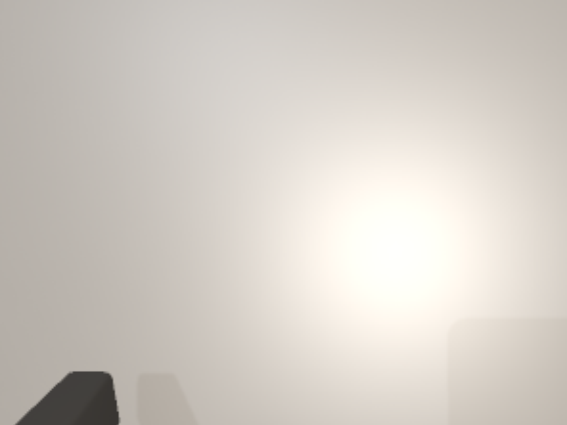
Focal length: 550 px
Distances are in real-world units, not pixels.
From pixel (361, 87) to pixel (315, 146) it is 0.7 inches.
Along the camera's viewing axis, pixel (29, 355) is 5.8 inches out.
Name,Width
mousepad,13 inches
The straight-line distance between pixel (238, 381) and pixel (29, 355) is 2.1 inches.
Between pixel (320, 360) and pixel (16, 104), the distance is 3.8 inches.
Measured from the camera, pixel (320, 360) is 5.4 inches away.
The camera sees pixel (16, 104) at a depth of 5.8 inches.
